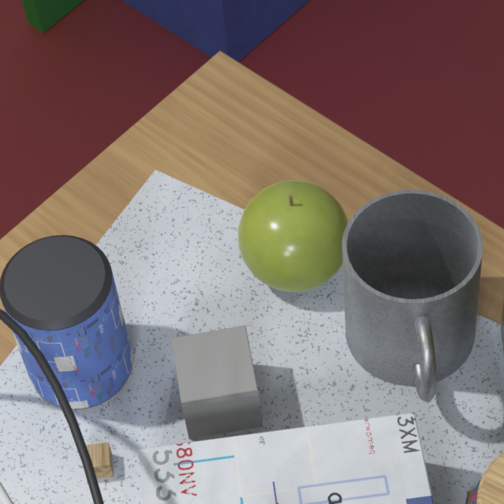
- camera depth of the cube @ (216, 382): 99.6 centimetres.
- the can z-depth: 96.7 centimetres.
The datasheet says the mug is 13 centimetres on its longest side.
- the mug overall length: 13 centimetres.
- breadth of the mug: 8.4 centimetres.
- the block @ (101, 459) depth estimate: 98.9 centimetres.
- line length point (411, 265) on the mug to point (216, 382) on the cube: 17 centimetres.
